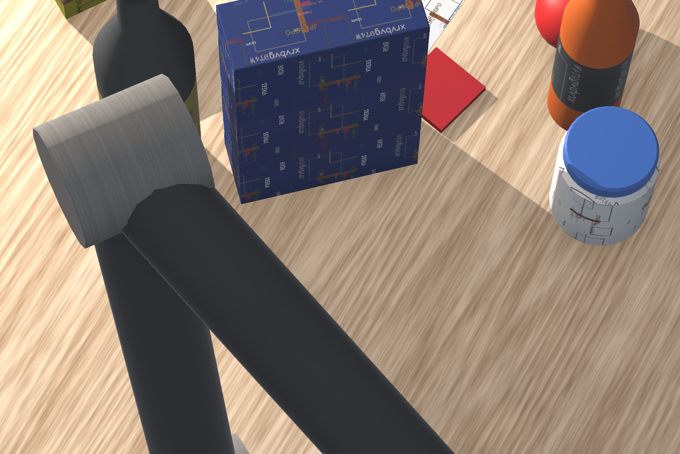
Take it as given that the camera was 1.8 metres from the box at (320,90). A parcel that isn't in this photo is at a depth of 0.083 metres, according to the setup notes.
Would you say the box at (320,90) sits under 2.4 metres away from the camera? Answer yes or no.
yes

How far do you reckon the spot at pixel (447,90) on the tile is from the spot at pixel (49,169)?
It comes to 0.7 metres.

